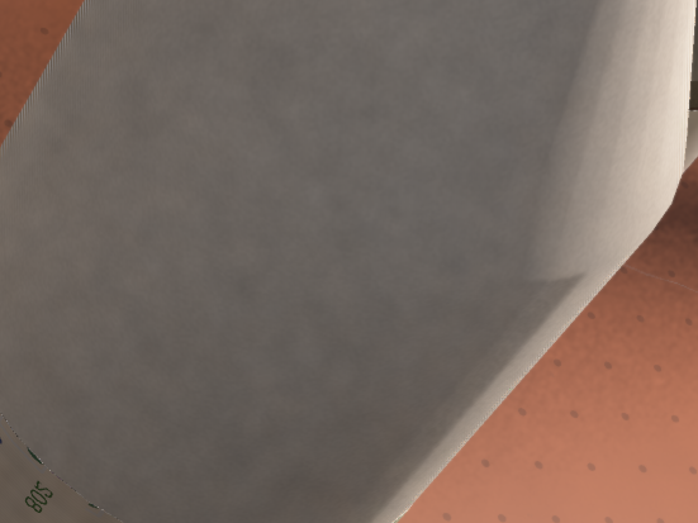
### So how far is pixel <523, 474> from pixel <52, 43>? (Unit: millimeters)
158

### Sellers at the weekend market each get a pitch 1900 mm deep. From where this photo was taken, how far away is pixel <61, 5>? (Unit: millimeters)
717

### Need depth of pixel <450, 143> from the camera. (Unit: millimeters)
376

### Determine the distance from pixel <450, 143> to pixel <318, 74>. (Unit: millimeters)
20

